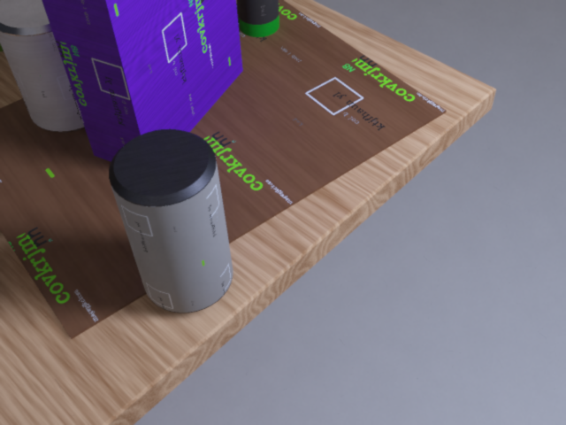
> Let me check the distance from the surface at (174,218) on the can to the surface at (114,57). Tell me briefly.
About 6 inches apart.
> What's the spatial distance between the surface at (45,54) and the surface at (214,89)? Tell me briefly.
5.9 inches
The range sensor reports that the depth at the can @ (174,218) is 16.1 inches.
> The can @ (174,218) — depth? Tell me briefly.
It's 16.1 inches away.
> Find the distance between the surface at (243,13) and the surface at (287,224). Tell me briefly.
I get 10.4 inches.
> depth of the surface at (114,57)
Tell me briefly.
That's 19.4 inches.
